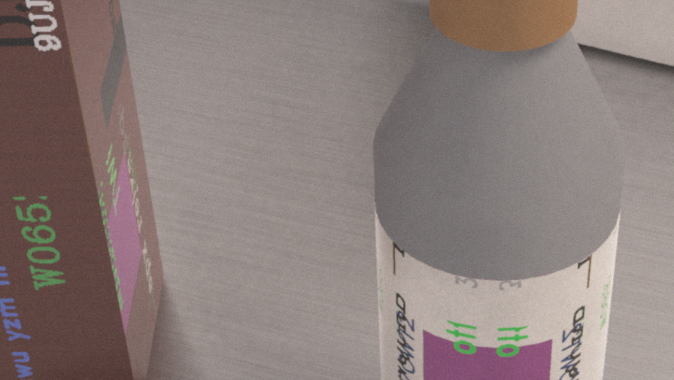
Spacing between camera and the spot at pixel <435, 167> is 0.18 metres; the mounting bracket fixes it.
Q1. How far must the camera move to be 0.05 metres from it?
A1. 0.13 metres

